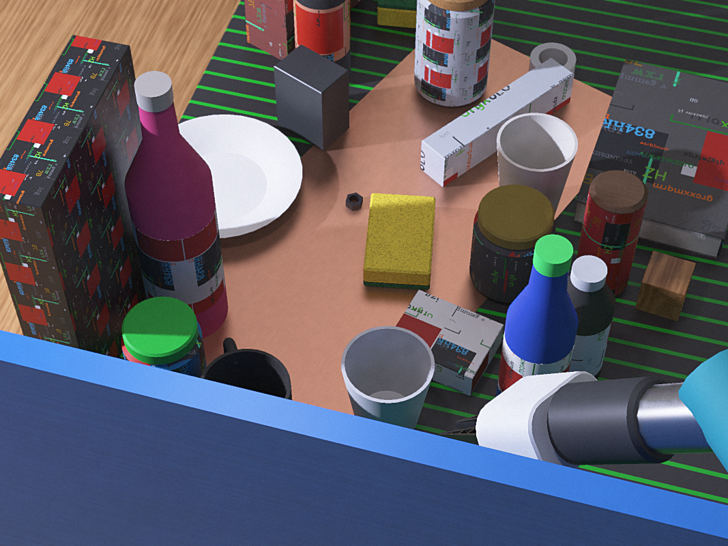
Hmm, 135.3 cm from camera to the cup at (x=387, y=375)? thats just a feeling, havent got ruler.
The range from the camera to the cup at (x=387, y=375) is 129 cm.
